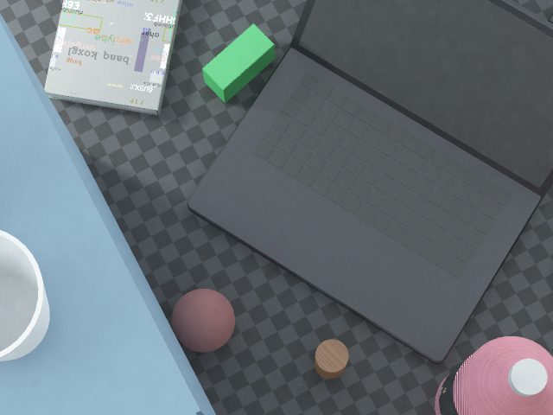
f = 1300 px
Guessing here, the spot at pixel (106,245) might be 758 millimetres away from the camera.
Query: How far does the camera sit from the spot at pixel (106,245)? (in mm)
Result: 879 millimetres
